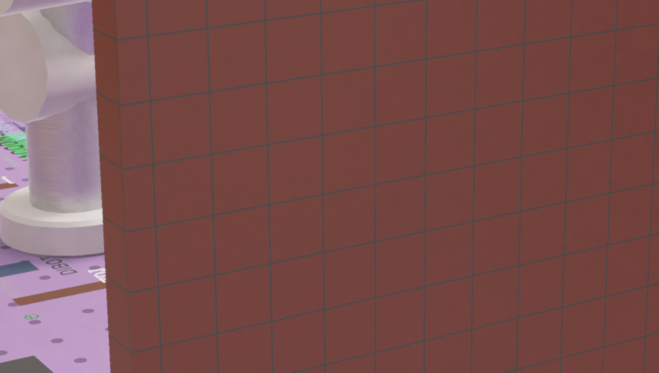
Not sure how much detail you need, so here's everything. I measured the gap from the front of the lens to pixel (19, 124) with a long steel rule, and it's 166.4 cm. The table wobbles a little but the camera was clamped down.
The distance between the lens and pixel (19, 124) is 166.4 cm.
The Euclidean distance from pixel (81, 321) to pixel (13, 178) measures 34.1 cm.
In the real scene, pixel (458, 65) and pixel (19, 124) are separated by 117.8 cm, point to point.
